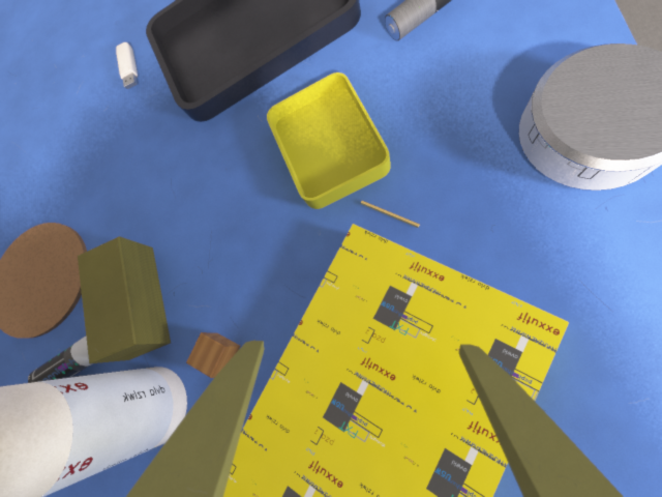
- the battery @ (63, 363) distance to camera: 251 millimetres
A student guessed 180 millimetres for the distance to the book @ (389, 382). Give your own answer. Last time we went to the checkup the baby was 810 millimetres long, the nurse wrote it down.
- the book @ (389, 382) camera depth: 197 millimetres
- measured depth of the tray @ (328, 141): 266 millimetres
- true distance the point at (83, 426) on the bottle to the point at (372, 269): 175 millimetres
